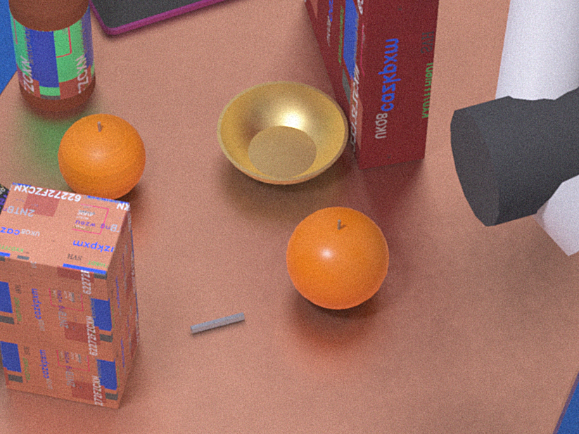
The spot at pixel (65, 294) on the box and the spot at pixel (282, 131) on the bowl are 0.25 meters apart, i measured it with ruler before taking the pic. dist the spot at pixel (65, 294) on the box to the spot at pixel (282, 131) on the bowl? 0.25 meters.
